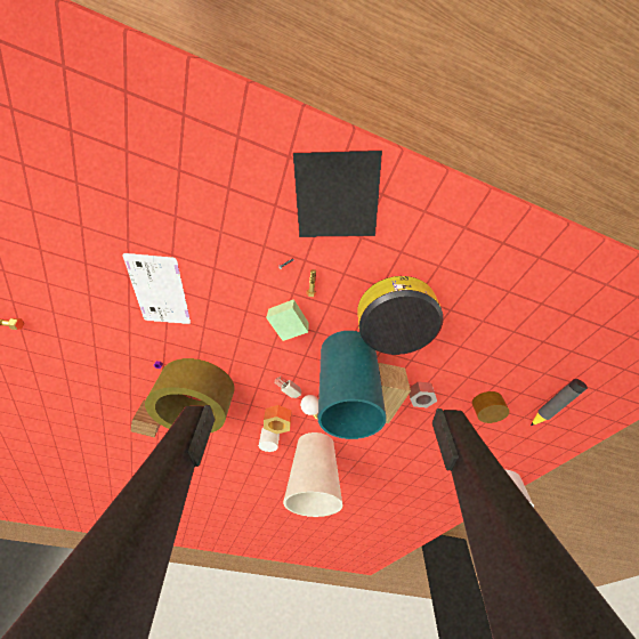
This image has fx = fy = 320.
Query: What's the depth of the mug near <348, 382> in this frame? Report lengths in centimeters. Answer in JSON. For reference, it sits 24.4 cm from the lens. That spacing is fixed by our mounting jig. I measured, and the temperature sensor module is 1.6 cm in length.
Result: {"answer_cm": 24.4}
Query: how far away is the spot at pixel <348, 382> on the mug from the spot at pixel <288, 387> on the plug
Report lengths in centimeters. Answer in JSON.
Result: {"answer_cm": 10.7}
